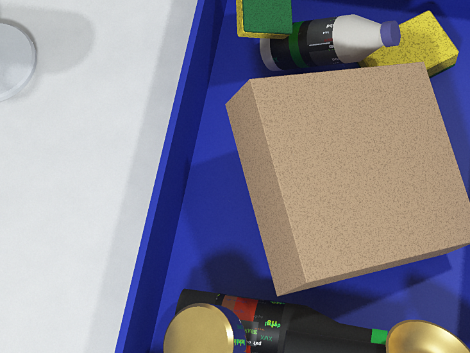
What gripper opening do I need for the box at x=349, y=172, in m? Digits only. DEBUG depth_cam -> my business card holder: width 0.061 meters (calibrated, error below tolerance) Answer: 0.238
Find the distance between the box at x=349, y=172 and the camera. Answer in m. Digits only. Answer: 0.922
